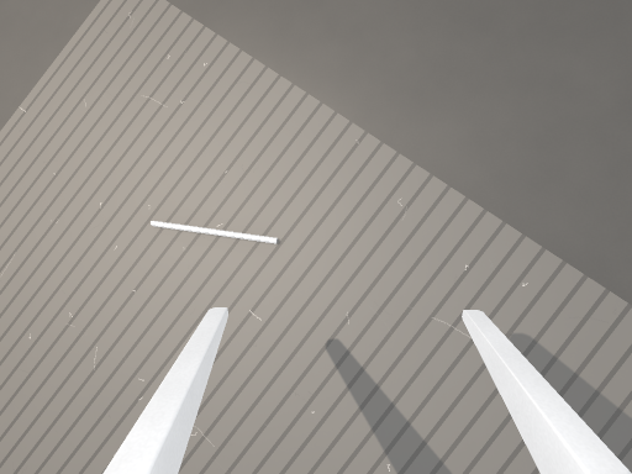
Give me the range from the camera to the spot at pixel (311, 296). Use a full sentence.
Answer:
The range from the camera to the spot at pixel (311, 296) is 7.1 in.
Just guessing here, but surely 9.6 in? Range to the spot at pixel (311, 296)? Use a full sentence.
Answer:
The range from the camera to the spot at pixel (311, 296) is 7.1 in.
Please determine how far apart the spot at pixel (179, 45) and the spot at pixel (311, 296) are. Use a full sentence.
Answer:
The distance from the spot at pixel (179, 45) to the spot at pixel (311, 296) is 6.6 in.
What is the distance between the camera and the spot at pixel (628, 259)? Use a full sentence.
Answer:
Measured from the camera, the spot at pixel (628, 259) is 6.2 in away.
